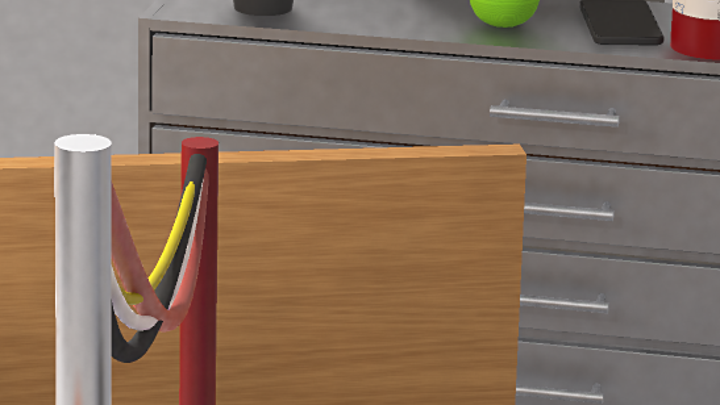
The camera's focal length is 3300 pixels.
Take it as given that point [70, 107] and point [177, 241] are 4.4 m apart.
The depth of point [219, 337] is 2.72 m.
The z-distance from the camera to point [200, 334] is 2.36 m.
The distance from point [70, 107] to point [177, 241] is 4.4 m.
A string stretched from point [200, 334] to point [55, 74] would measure 4.45 m.
